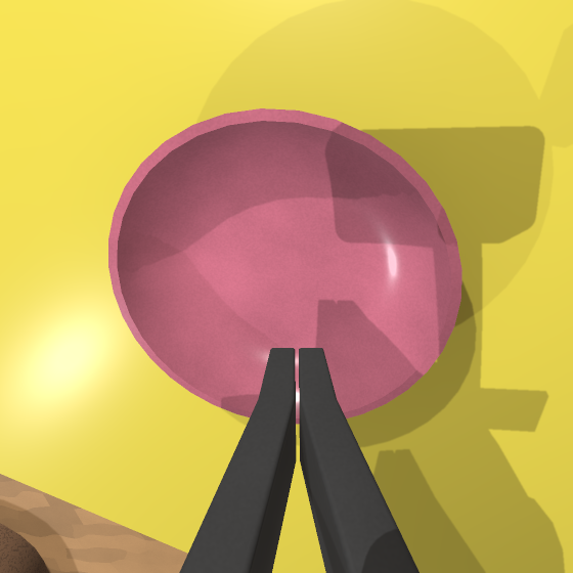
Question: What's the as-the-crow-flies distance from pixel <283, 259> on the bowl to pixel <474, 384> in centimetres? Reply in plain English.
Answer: ~9 cm

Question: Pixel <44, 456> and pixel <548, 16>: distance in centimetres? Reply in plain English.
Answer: That's roughly 28 cm.

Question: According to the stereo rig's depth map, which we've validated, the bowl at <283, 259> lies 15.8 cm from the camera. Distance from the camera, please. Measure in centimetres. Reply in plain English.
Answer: 15.8 cm, as you mentioned.

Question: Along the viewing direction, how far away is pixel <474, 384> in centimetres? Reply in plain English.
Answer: 17.7 cm from the camera.

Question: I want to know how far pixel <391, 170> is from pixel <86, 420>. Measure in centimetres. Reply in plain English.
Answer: 18.6 cm

